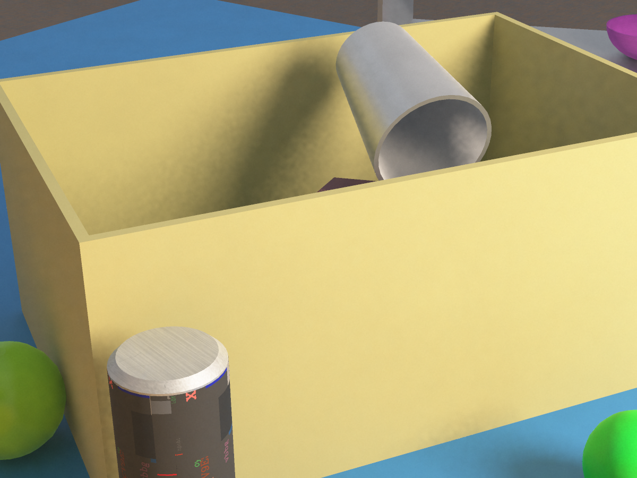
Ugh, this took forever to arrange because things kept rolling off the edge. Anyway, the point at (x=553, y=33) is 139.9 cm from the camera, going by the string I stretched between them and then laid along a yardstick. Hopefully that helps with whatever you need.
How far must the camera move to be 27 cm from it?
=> 112.9 cm
